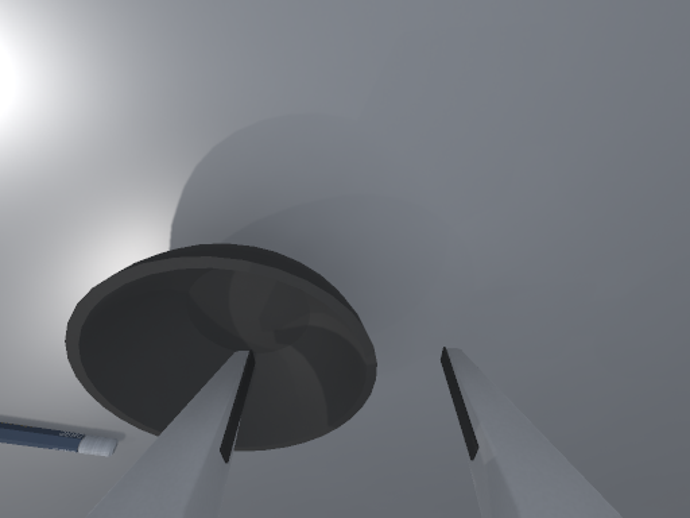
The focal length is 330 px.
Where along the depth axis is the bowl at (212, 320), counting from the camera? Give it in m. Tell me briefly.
About 0.114m.

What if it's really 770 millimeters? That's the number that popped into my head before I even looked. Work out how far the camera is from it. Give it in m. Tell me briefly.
Close to 0.114m.

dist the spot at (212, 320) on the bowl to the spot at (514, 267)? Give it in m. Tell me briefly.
Around 0.106m.

